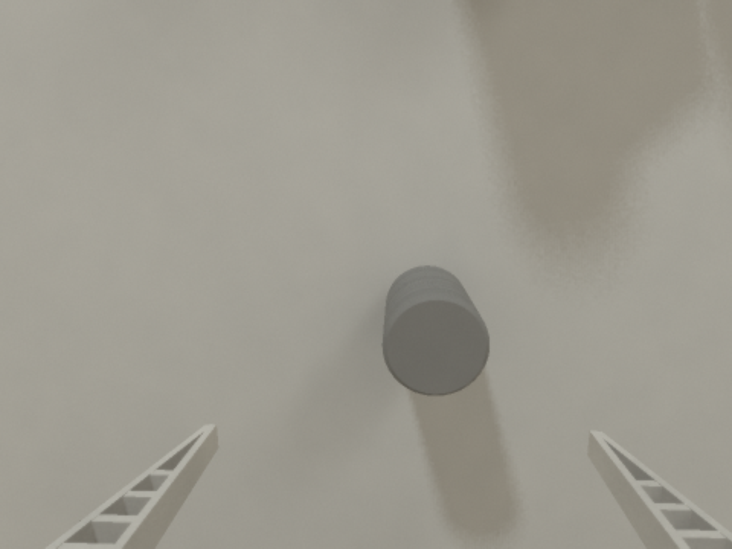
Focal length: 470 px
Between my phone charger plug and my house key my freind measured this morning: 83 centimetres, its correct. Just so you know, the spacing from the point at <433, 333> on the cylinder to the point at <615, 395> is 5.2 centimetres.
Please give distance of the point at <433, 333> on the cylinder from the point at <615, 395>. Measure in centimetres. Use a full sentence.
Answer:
From the point at <433, 333> on the cylinder to the point at <615, 395> it is 5.2 centimetres.
